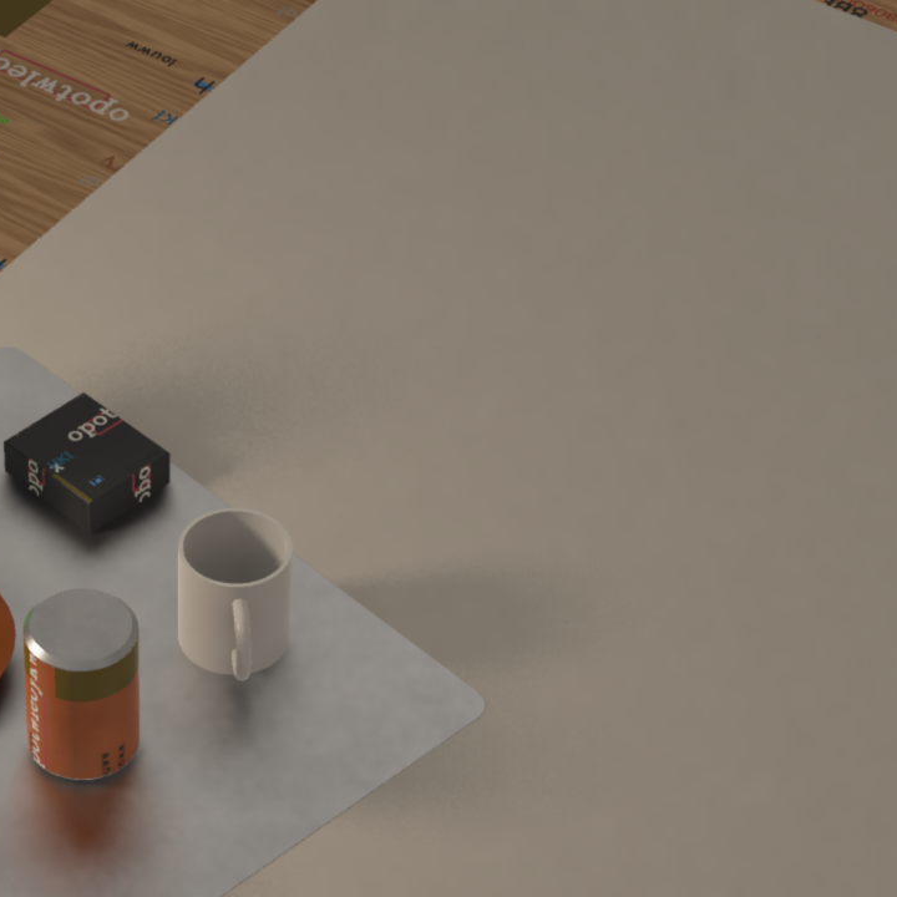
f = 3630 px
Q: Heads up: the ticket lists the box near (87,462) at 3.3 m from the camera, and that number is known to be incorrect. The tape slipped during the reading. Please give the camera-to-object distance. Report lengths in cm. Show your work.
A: Physical span ≈ 9.7 cm
Opposite edges: (33, 422), (140, 500)
Apparent span = √((140 − 33)² + (500 − 422)²) = 132 px
Distance = focal length × physical span ÷ apparent span = 3630 × 9.7 ÷ 132 = 266.8 cm
